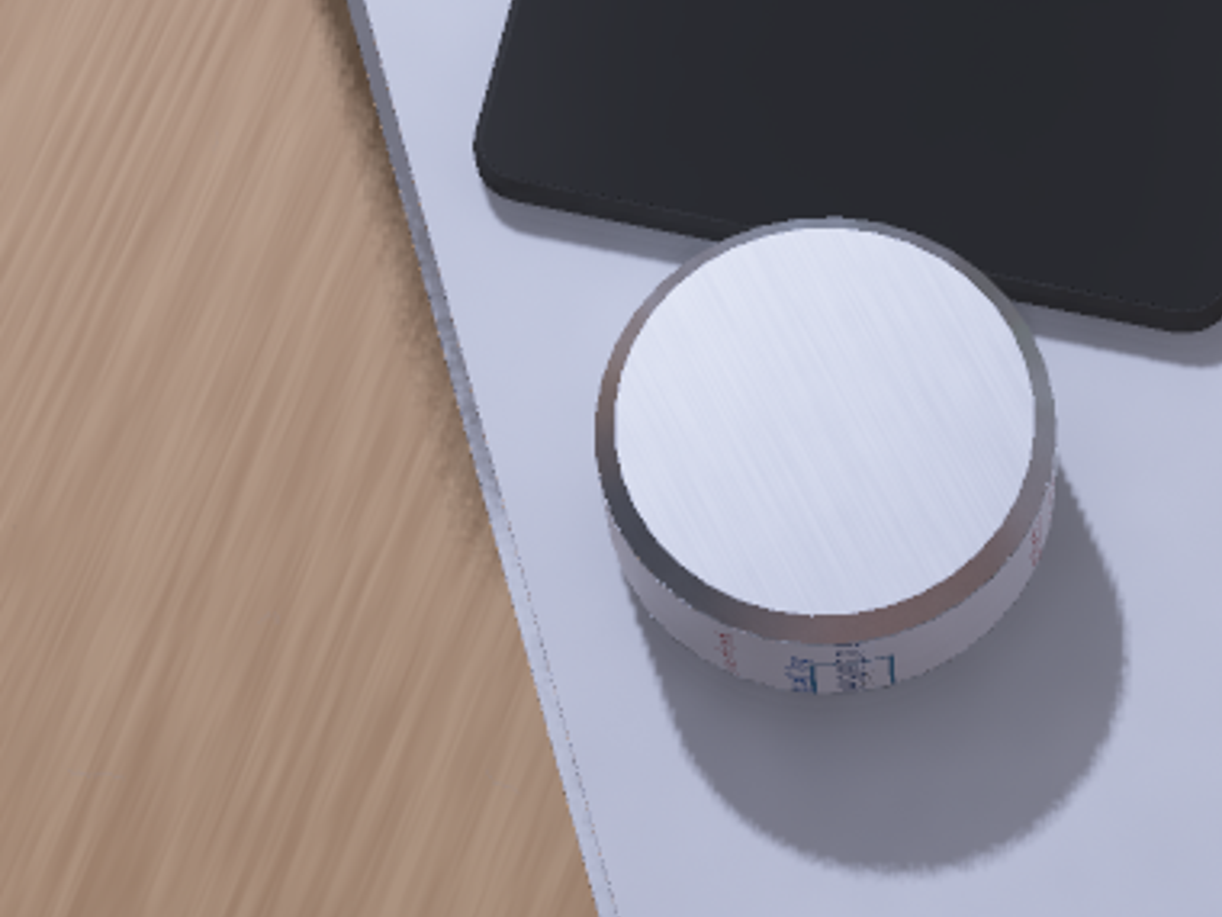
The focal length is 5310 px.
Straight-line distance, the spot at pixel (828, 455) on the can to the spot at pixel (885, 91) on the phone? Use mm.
Approx. 91 millimeters
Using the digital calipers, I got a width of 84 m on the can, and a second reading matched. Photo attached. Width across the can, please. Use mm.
Roughly 84 millimeters. The 84 m figure must have the wrong number or unit.
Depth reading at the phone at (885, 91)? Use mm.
Approx. 1027 millimeters
